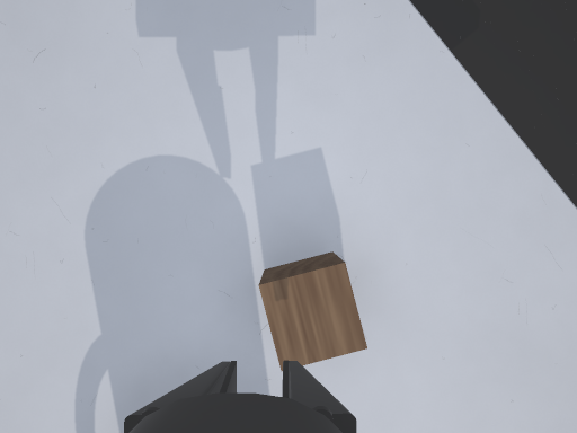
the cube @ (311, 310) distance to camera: 14.2 centimeters.
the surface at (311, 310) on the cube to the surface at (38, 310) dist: 15 centimeters.
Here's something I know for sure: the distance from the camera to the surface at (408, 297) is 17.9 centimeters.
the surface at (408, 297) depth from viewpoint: 17.9 centimeters.
